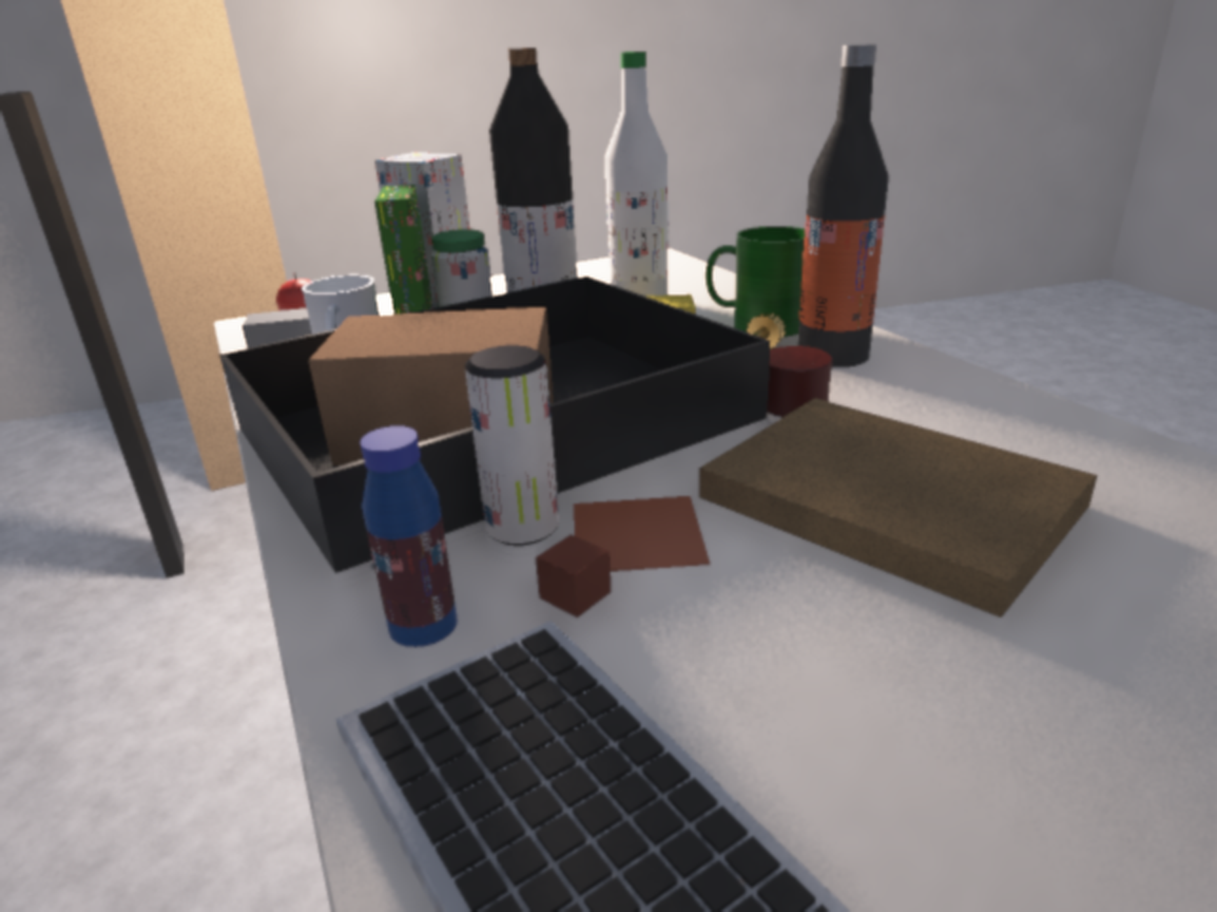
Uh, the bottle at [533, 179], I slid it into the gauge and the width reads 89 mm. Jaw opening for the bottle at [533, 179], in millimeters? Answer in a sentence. The width across the bottle at [533, 179] works out to 89 mm.
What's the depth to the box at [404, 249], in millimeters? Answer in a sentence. The z-distance from the camera to the box at [404, 249] is 959 mm.
